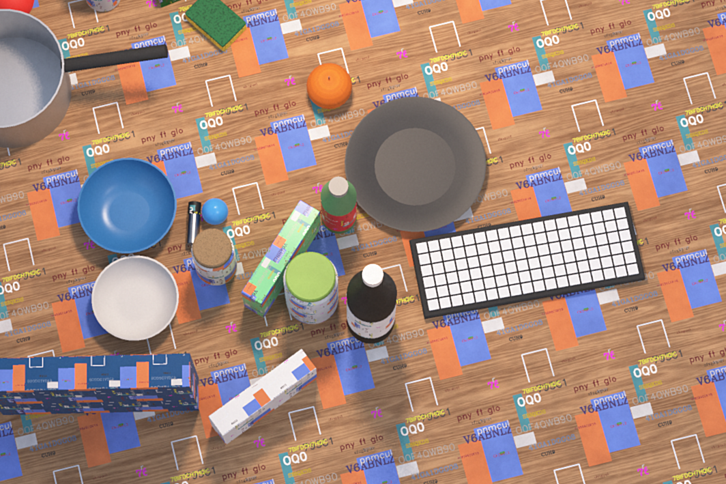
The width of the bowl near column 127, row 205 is 0.16 m.
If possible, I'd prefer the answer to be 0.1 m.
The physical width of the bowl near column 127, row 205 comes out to 0.16 m.
